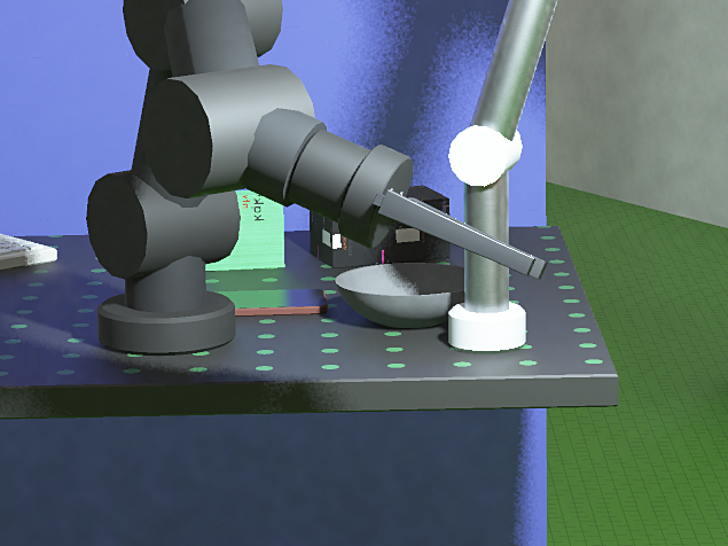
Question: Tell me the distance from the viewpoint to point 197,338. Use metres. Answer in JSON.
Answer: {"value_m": 2.69}

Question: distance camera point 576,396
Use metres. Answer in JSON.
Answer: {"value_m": 2.6}

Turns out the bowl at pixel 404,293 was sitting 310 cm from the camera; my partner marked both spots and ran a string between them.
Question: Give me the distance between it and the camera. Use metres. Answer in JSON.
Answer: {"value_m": 3.1}

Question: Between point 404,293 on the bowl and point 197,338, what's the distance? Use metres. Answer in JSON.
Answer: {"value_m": 0.28}

